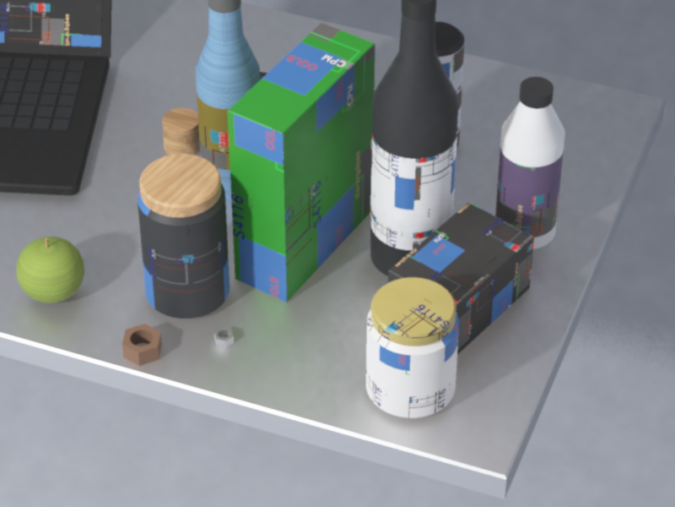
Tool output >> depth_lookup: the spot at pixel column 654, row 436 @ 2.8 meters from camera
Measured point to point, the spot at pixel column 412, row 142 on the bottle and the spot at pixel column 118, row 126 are 0.4 meters apart.
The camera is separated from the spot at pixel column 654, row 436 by 2.8 meters.
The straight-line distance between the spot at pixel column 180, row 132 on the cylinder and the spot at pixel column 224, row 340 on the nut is 0.3 meters.
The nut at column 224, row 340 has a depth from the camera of 1.9 meters.
